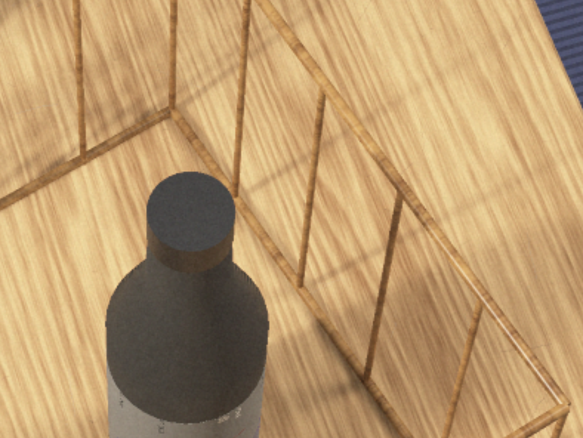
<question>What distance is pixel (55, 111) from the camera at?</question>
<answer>approx. 120 cm</answer>
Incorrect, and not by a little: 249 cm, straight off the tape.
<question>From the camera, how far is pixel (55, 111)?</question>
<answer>249 cm</answer>
